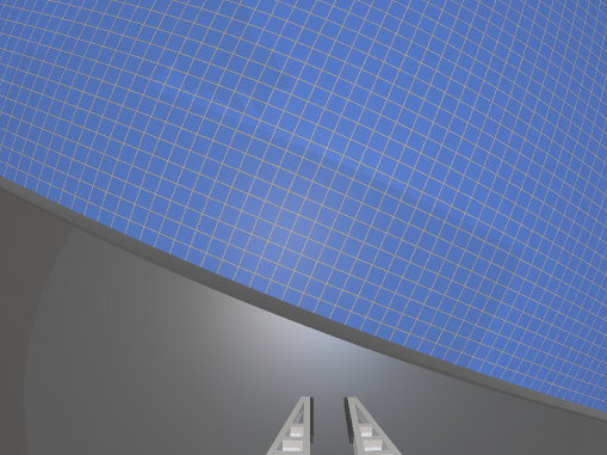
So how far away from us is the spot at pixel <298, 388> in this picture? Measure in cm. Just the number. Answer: 25.3
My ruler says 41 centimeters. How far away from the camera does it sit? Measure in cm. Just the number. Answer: 41
